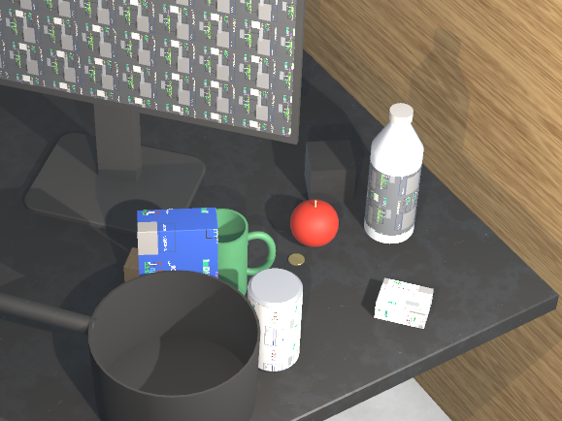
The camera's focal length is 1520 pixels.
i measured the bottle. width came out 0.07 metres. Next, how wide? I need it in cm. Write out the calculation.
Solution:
Real size = 7.0 cm (your figure)
There's nothing to calculate: the width is 7.0 cm.
